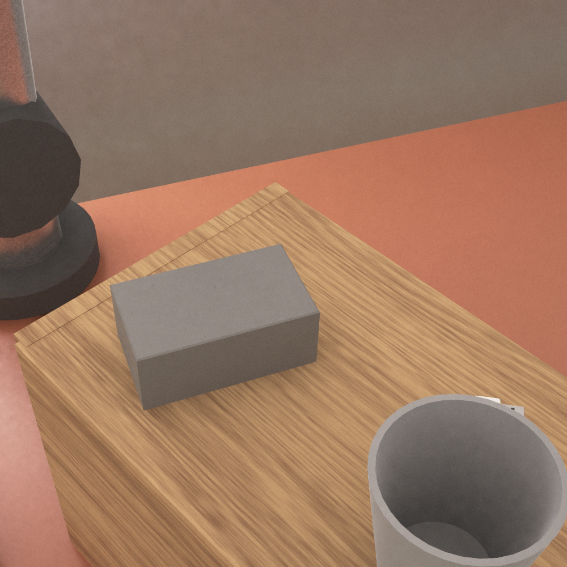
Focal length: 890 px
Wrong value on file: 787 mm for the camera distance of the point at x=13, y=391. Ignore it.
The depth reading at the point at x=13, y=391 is 720 mm.
